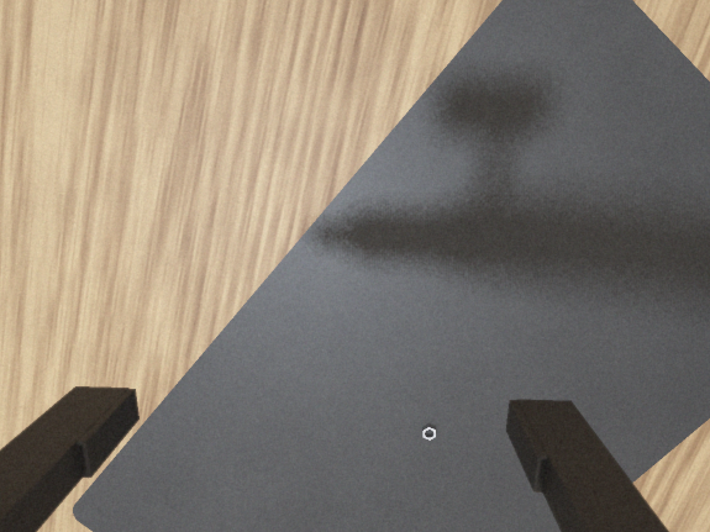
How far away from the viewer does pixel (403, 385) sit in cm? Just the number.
35.2
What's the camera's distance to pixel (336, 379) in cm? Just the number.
35.3
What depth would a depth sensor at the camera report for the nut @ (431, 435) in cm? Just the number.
35.6
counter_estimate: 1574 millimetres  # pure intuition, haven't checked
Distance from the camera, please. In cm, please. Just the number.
35.6
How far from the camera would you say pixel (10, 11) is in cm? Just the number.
31.2
